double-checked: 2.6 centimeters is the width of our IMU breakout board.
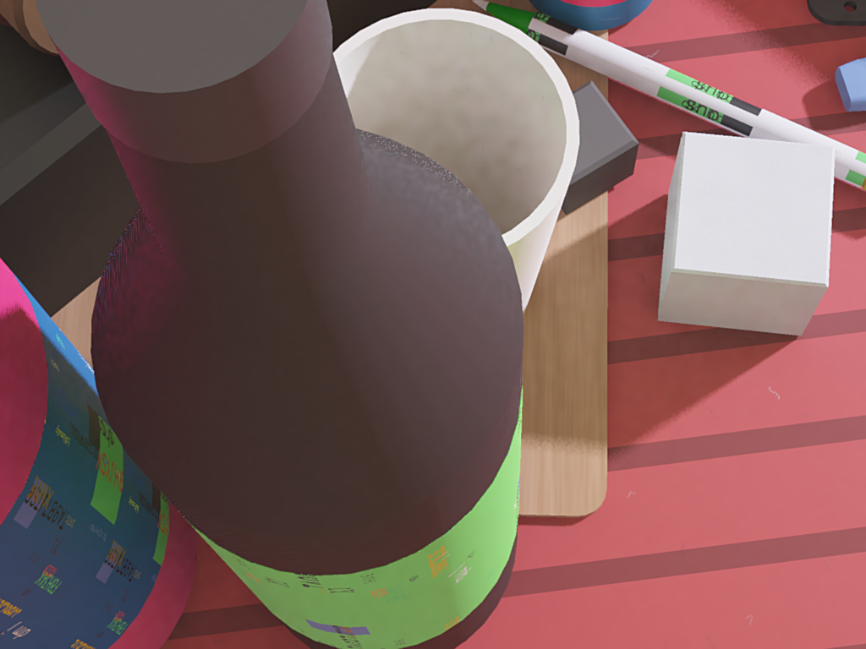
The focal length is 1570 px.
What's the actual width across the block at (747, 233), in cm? 4.6 centimeters
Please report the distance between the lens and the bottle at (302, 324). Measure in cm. 22.4 centimeters
